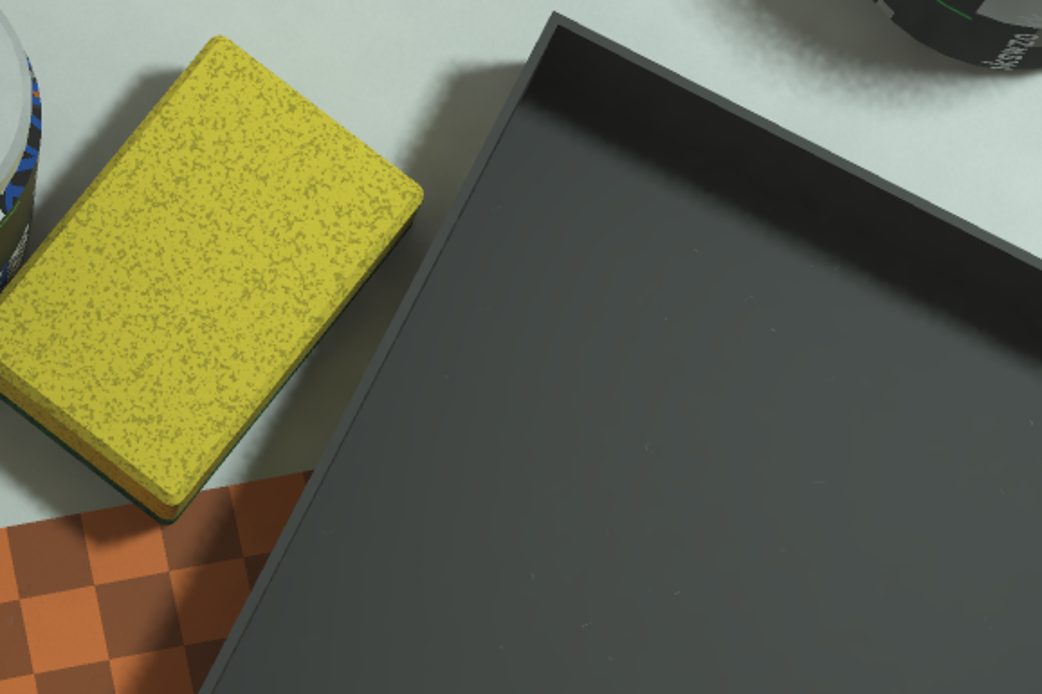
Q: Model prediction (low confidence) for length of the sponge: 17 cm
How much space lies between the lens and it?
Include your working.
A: Physical span: about 9.4 cm
Edge pixels: (58, 443), (323, 112)
Apparent span = sqrt((323 - 58)^2 + (443 - 112)^2) = 424 px
Focal length: about 4870 px
Depth = focal length * physical span / apparent span = 4870 * 9.4 / 424 = 108.0 cm
